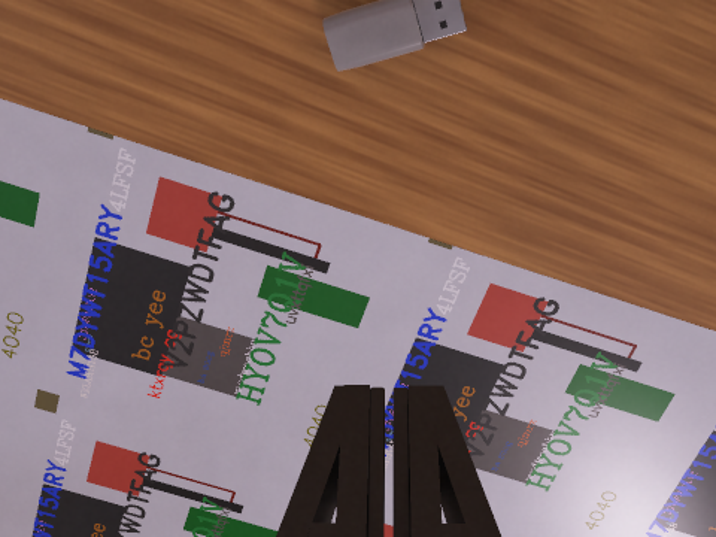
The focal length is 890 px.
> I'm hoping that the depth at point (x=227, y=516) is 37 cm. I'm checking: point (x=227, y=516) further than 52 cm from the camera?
No
